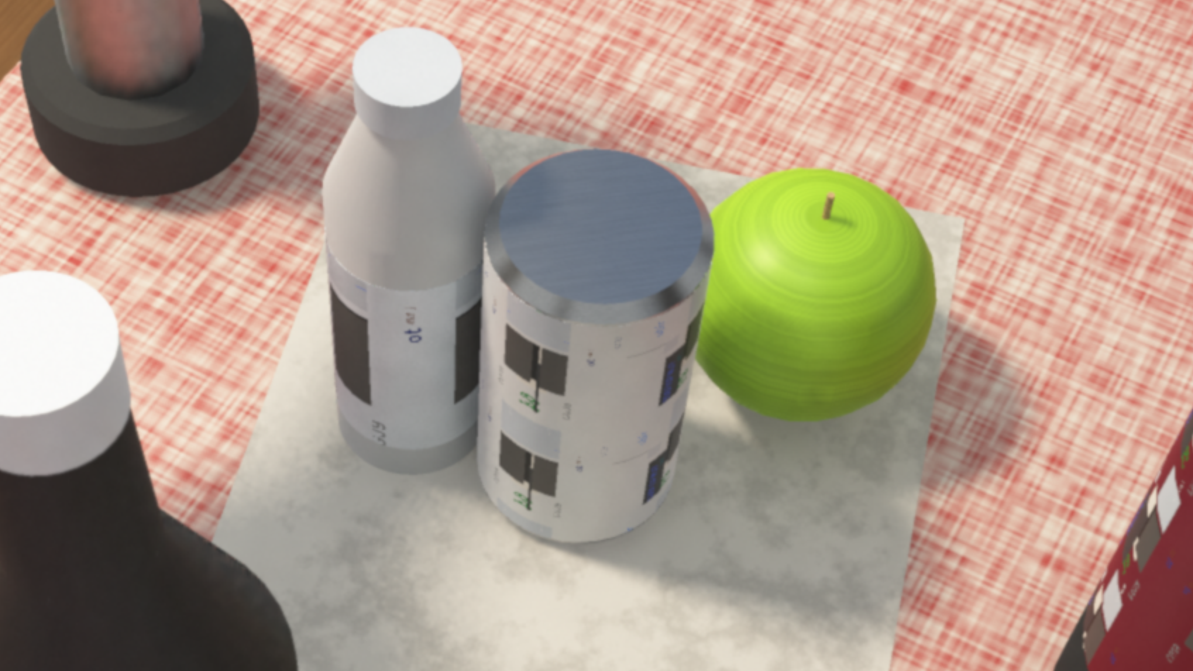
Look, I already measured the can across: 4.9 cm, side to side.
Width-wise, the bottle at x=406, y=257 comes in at 3.6 cm.
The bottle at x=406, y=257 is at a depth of 45.6 cm.
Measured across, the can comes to 4.9 cm.
